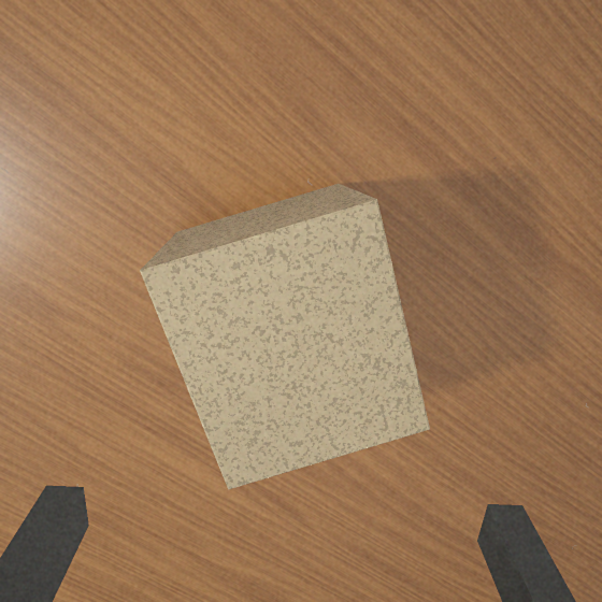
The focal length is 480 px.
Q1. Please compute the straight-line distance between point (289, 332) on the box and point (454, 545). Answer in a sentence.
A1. The straight-line distance between point (289, 332) on the box and point (454, 545) is 26.7 centimetres.

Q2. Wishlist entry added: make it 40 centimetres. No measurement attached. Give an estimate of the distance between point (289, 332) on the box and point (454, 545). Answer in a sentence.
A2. A string stretched from point (289, 332) on the box to point (454, 545) would measure 26.7 centimetres.

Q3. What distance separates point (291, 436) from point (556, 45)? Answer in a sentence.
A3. From point (291, 436) to point (556, 45) it is 25.3 centimetres.

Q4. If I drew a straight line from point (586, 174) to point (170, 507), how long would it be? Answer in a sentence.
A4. The straight-line distance between point (586, 174) and point (170, 507) is 34.3 centimetres.

